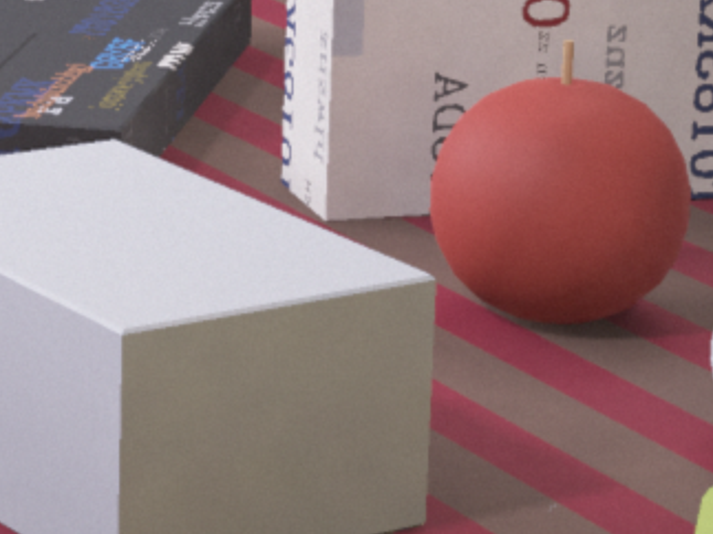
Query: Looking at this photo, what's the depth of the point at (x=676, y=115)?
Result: 93 cm
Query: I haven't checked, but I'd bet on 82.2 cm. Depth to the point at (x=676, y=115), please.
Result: 93 cm
